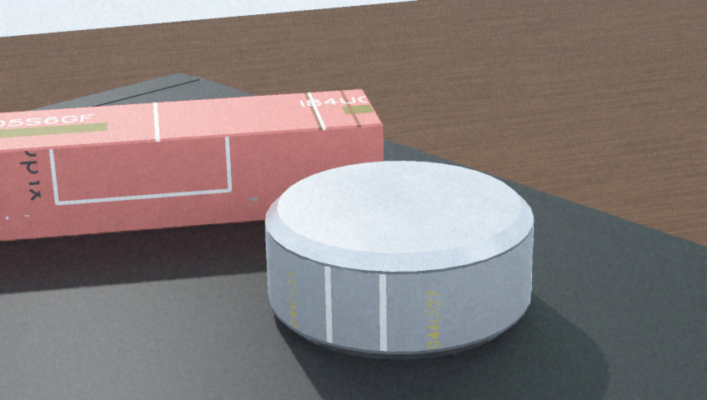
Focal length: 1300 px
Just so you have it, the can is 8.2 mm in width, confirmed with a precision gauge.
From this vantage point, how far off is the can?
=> ~37.6cm
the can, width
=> That 8.2 mm doesn't fit this picture. I'd estimate 8.2cm.
